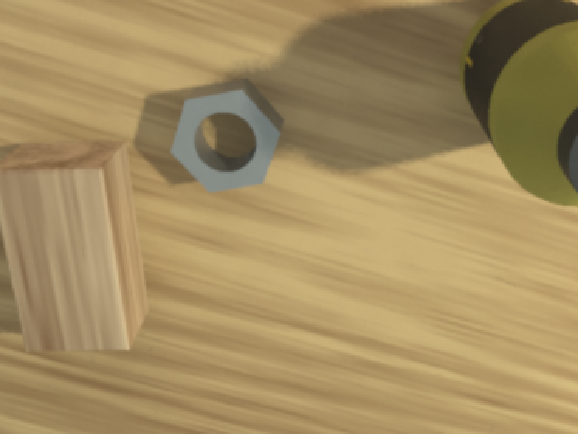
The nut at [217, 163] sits 33 cm from the camera.
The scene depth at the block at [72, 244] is 31.9 cm.
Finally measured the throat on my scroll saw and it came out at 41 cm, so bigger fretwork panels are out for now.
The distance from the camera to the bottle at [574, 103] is 21.8 cm.
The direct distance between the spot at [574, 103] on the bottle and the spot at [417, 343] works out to 17.7 cm.
